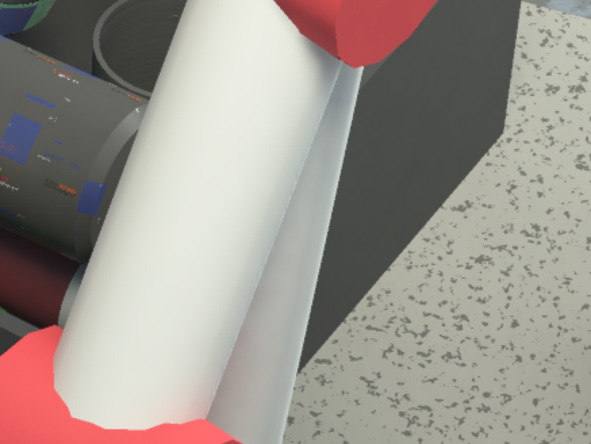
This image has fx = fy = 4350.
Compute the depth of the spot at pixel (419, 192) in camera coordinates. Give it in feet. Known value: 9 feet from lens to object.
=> 9 feet
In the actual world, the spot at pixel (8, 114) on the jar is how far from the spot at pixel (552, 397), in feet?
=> 1.3 feet
